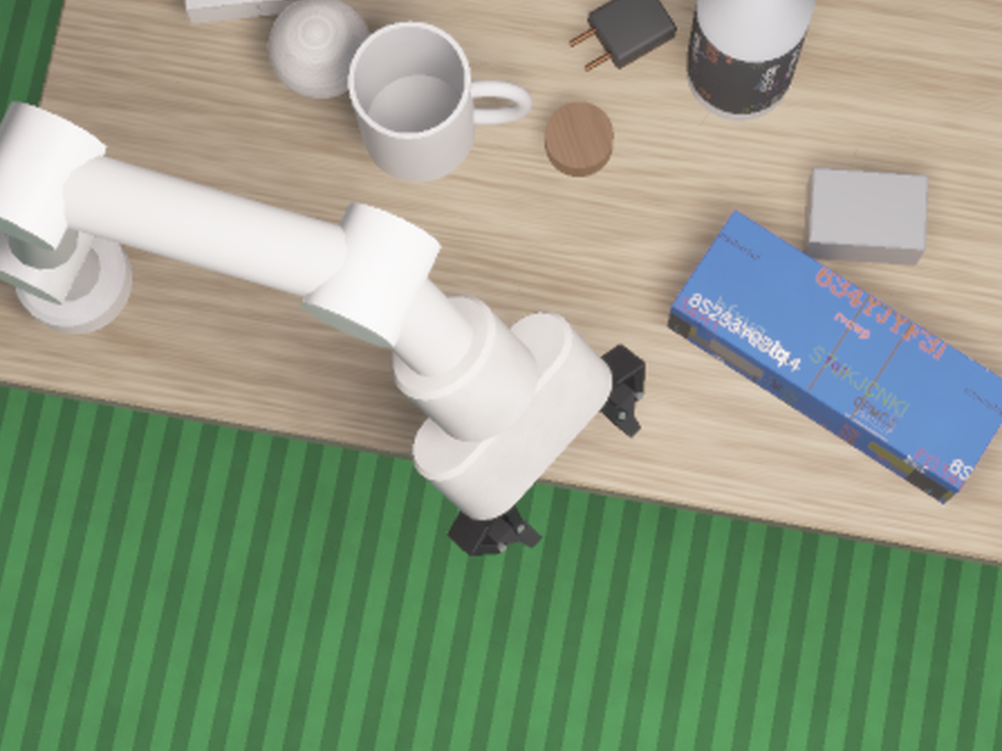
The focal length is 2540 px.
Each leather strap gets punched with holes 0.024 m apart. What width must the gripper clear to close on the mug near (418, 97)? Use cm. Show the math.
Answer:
Distance ≈ 153.9 cm
Edges: (363, 139), (467, 61)
Apparent span = sqrt((467 - 363)^2 + (139 - 61)^2) = 130 px
True span = distance * apparent span / focal length = 153.9 * 130 / 2540 = 7.9 cm
